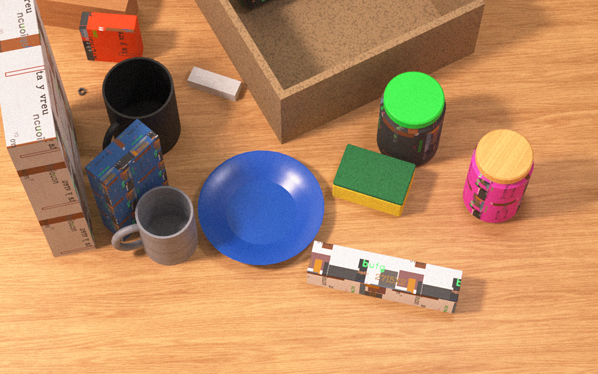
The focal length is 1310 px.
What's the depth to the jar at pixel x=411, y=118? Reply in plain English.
Relative to the camera, the jar at pixel x=411, y=118 sits at a depth of 1.62 m.
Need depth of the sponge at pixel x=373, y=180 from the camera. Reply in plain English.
The camera is separated from the sponge at pixel x=373, y=180 by 1.67 m.
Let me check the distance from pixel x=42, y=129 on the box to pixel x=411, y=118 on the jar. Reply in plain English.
From pixel x=42, y=129 on the box to pixel x=411, y=118 on the jar it is 0.47 m.
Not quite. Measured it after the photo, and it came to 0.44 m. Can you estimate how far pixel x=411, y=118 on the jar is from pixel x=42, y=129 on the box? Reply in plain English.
In the real scene, pixel x=42, y=129 on the box and pixel x=411, y=118 on the jar are separated by 0.44 m, point to point.
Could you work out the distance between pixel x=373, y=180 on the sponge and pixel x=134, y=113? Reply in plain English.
A string stretched from pixel x=373, y=180 on the sponge to pixel x=134, y=113 would measure 0.32 m.
